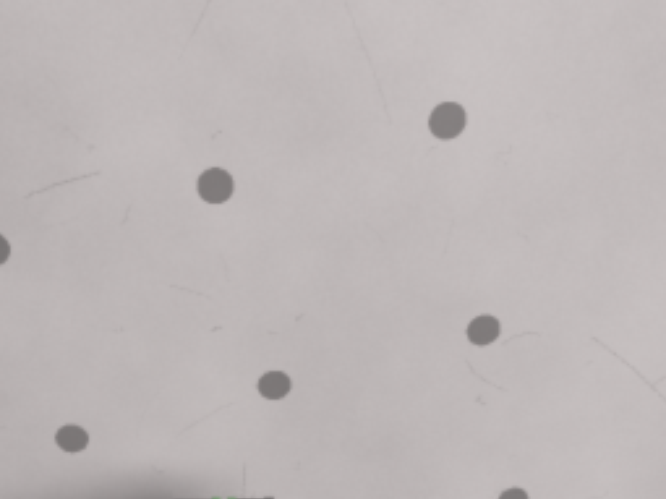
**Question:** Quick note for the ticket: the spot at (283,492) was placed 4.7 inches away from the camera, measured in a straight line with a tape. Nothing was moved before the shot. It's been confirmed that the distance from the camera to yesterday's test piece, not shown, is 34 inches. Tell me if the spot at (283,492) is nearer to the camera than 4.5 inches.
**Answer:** No.

